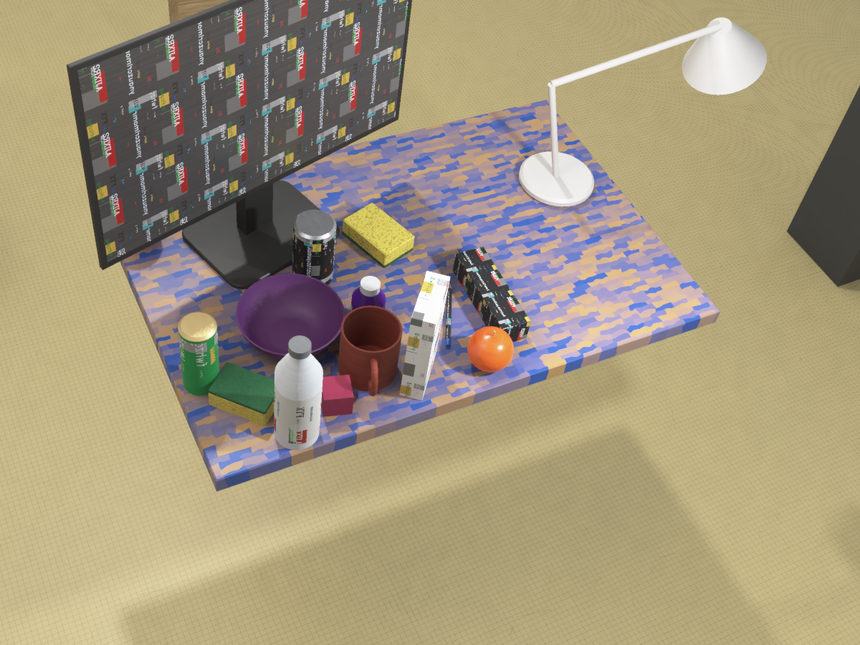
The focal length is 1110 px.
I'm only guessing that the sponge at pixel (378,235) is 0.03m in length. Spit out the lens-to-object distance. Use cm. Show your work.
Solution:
Actual span ≈ 11.2 cm
Edge pixels: (352, 214), (403, 255)
Span in pixels = sqrt((403 - 352)^2 + (255 - 214)^2) = 65 px
Distance from the camera = focal length * actual span / span in pixels = 1110 * 11.2 / 65 = 191.3 cm
